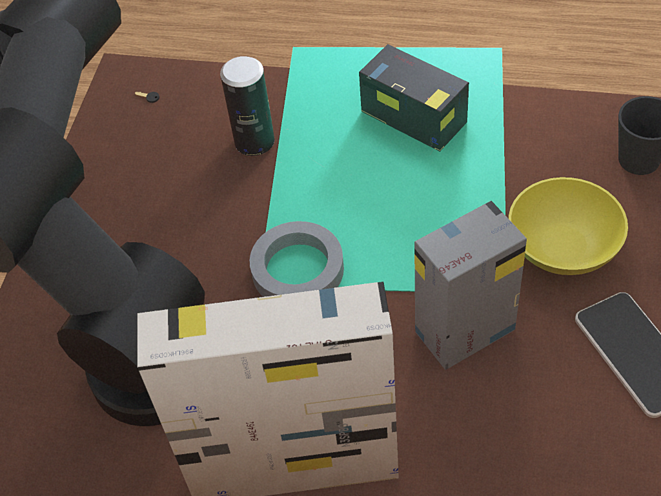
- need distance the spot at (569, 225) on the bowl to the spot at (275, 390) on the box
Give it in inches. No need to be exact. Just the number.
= 20
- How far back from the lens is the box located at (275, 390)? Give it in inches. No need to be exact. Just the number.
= 37
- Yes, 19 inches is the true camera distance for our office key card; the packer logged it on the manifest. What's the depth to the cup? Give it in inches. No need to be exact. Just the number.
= 52
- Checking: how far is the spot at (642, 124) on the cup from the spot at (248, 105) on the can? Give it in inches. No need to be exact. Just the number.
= 19
